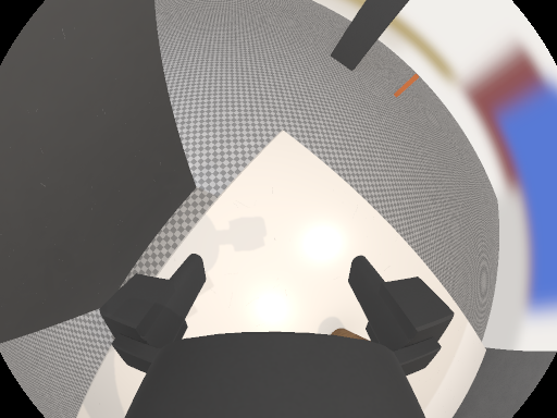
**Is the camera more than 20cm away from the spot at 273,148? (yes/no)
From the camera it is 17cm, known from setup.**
no

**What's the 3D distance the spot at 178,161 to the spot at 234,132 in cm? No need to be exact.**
42cm

